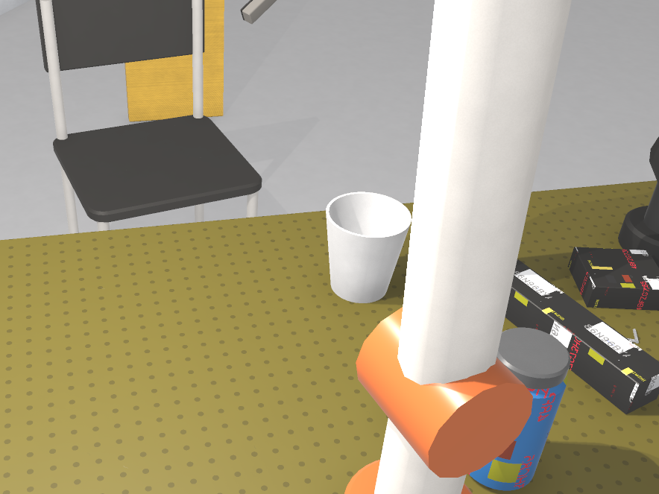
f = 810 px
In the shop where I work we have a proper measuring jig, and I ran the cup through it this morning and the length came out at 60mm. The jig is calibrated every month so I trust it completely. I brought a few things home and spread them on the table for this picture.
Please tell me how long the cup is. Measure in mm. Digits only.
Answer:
60
